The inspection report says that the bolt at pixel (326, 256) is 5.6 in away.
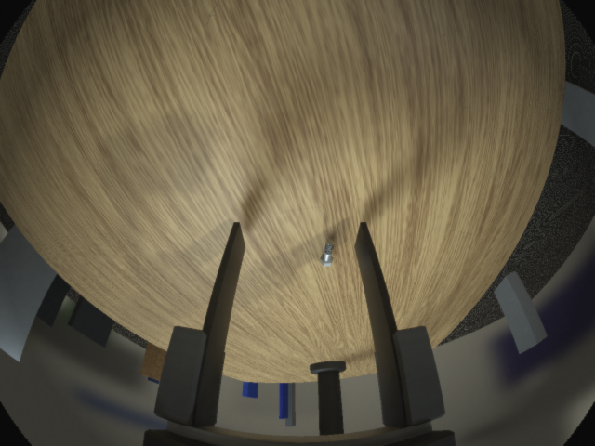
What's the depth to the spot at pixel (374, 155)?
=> 4 in
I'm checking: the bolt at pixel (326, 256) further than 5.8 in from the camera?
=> no
